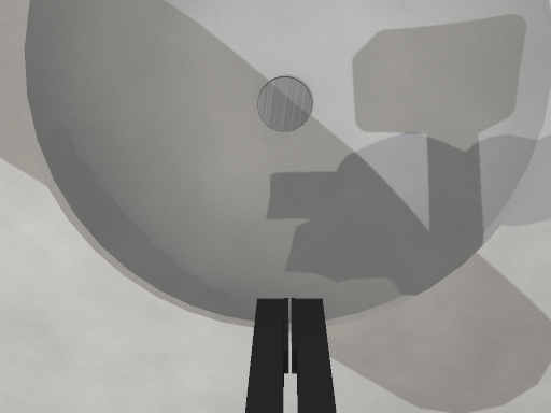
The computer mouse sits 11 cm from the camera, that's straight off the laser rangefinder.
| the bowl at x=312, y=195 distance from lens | 16 cm. |
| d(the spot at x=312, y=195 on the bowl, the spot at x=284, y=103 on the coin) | 3.9 cm. |
